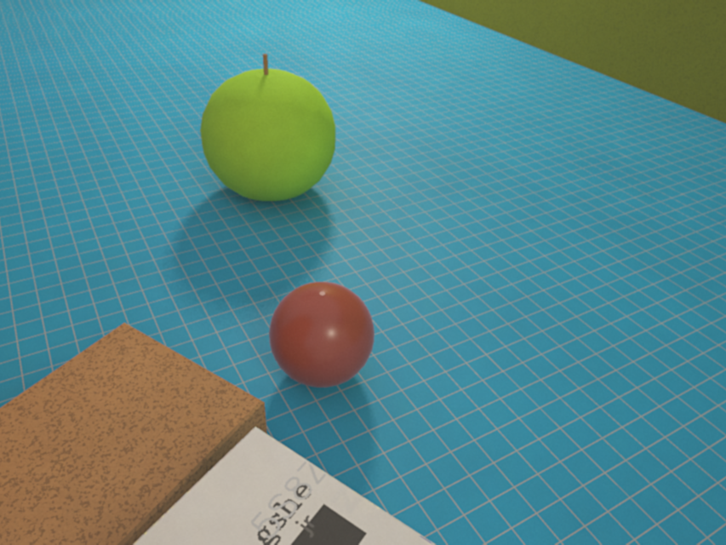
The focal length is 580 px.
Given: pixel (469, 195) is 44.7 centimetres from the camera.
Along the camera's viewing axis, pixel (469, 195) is 44.7 centimetres out.
